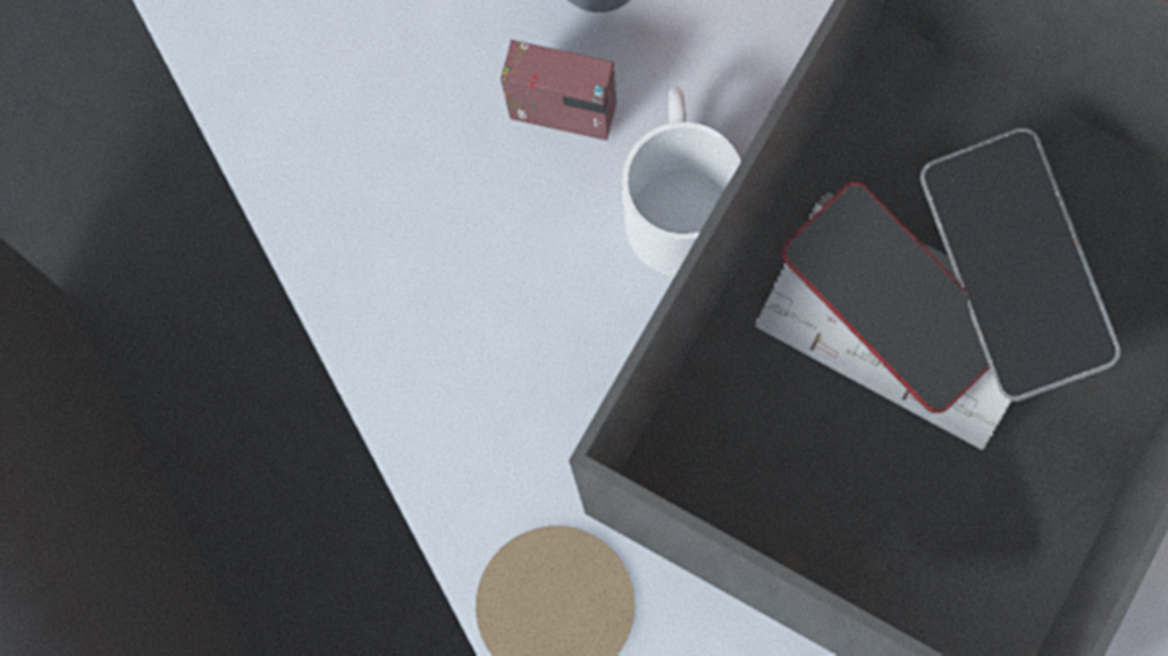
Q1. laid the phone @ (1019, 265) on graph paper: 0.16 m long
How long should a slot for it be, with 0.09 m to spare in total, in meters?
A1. 0.25 m

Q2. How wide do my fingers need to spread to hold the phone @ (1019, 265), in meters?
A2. 0.08 m

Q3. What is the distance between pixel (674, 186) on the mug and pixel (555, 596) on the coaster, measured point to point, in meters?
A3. 0.28 m

